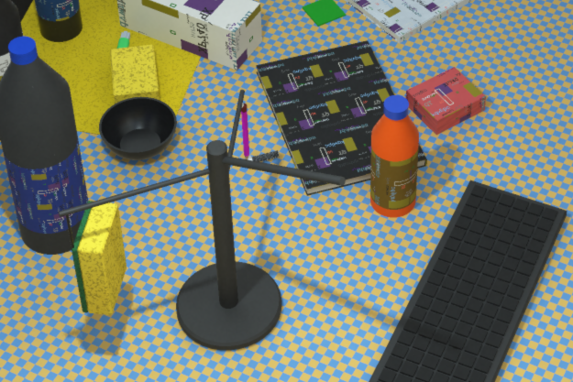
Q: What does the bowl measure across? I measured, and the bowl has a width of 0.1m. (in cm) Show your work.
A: Actual size ≈ 10.0 cm (given)
Answer: 10.0 cm
